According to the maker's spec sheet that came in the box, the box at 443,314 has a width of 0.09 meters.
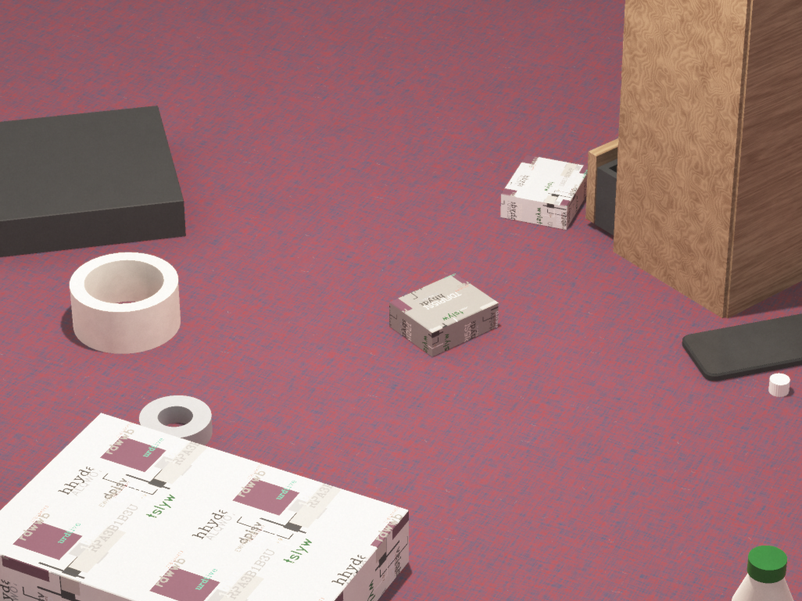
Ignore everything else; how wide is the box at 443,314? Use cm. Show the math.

Physical size ≈ 9.0 cm (your figure)
No estimate is needed, so the answer is 9.0 cm.
